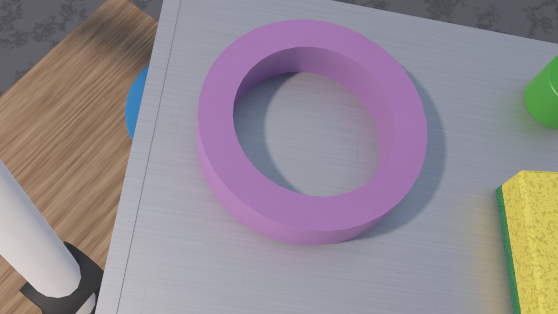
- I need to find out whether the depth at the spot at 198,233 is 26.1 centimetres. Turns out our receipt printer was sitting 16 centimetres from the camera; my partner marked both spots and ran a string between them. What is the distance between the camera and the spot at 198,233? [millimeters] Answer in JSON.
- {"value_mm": 295}
